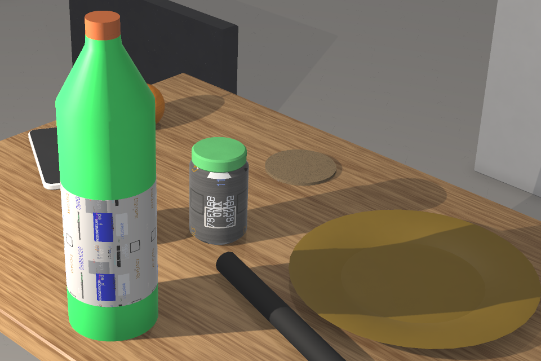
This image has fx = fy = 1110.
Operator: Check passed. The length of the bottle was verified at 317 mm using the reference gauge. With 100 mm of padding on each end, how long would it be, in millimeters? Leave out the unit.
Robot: 517
